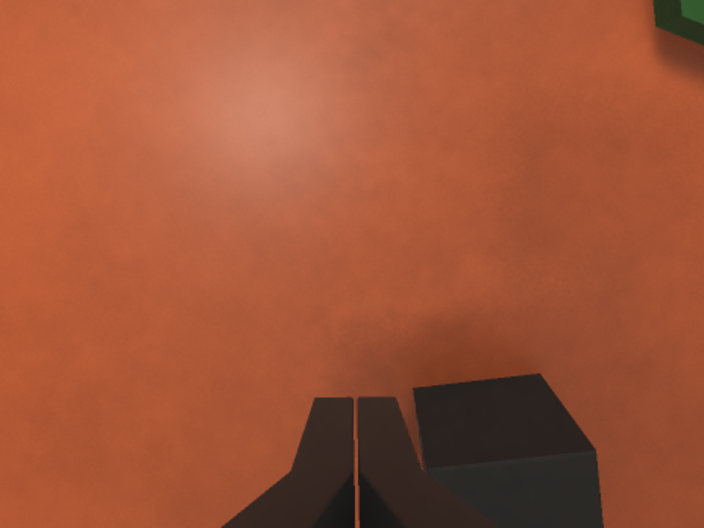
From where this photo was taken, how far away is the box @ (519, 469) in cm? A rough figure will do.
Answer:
19 cm
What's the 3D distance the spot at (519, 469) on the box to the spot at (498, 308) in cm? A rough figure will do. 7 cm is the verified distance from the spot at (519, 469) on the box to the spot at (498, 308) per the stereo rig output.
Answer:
7 cm
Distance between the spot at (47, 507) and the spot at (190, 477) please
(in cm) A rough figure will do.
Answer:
6 cm
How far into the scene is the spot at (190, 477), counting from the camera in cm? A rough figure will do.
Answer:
26 cm
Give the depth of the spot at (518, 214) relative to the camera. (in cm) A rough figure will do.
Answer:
24 cm
